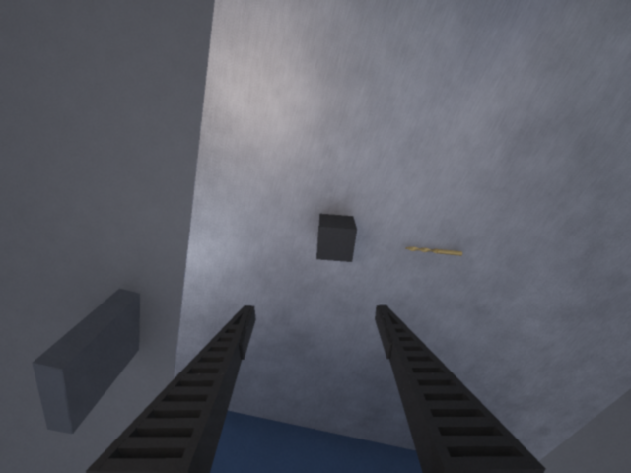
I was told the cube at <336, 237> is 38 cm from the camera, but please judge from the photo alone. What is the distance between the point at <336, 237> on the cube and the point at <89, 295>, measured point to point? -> 177.3 cm
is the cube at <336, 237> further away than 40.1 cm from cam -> no
